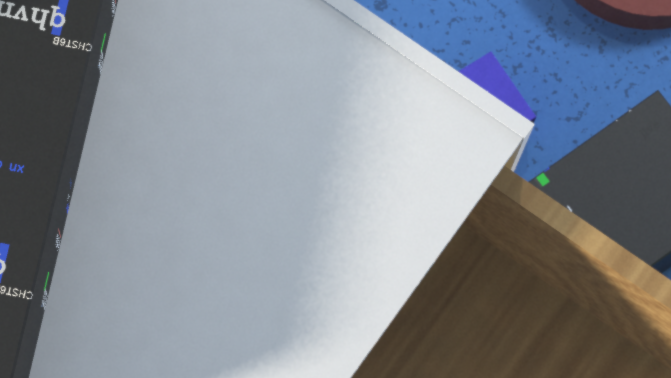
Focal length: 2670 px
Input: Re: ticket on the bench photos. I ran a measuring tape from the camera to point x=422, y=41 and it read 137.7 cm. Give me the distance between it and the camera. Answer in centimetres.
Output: 137.7 cm
